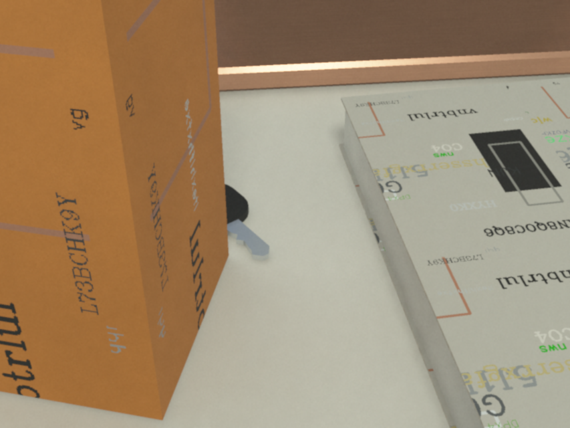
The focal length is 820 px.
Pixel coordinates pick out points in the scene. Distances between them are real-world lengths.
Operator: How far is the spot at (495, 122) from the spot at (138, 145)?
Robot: 170 millimeters
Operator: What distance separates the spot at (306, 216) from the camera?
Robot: 301 millimeters
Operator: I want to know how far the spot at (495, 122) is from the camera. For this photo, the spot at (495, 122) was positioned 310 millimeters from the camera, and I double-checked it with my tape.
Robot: 310 millimeters
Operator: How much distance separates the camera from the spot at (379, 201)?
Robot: 287 millimeters
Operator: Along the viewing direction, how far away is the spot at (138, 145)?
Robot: 182 millimeters
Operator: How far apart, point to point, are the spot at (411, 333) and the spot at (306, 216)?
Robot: 67 millimeters
